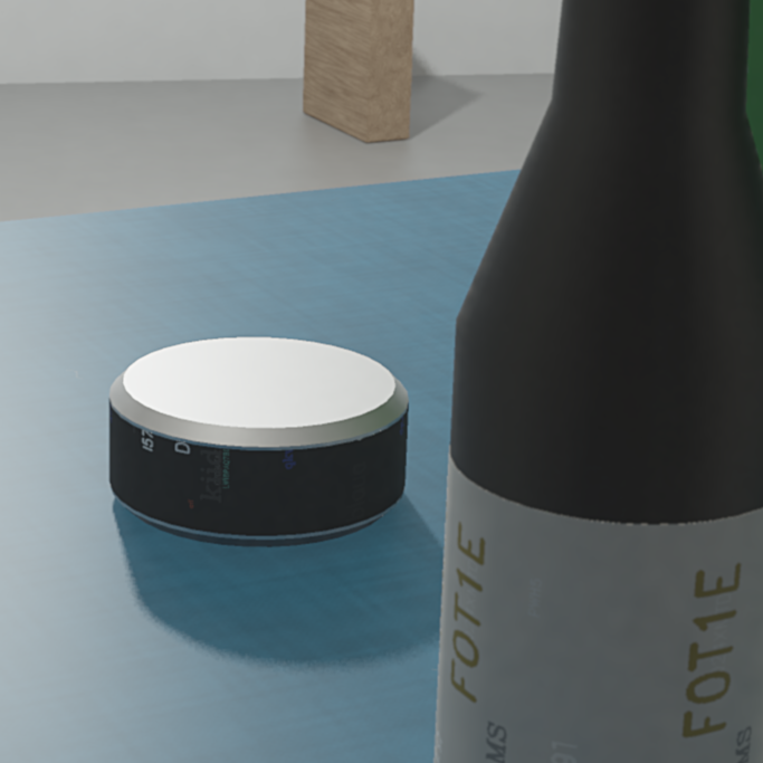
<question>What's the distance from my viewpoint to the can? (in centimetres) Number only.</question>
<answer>65.4</answer>
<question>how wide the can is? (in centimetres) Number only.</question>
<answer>8.3</answer>
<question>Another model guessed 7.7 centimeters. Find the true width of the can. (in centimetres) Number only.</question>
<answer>8.3</answer>
